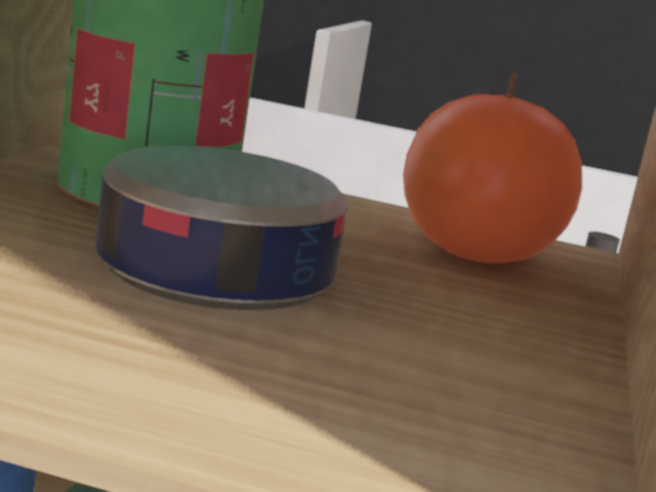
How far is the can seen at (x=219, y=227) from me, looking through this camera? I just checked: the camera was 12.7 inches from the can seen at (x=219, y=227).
12.7 inches
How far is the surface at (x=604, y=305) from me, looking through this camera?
15.9 inches
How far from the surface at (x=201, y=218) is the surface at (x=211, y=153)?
2.8 inches
